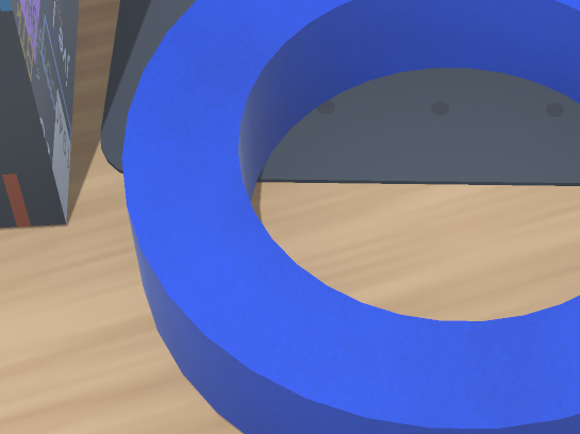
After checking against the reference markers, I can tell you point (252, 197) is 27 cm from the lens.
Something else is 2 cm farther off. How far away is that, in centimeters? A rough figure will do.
29 cm.

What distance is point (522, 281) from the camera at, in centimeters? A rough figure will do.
26 cm.

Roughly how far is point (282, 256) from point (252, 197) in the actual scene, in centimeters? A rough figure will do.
3 cm.

